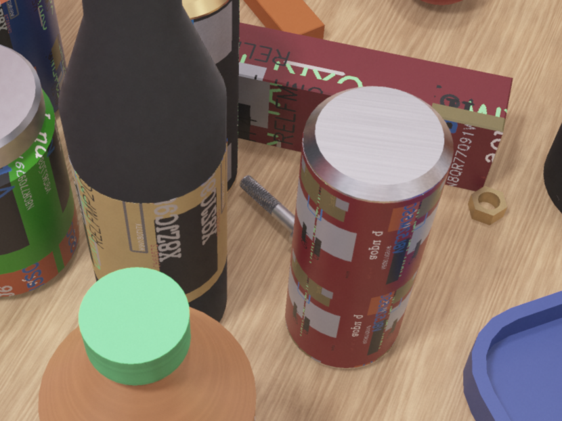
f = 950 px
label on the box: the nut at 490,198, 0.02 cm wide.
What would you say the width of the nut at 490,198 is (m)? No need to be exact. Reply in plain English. Roughly 0.02 meters. The 0.02 cm figure must have the wrong number or unit.
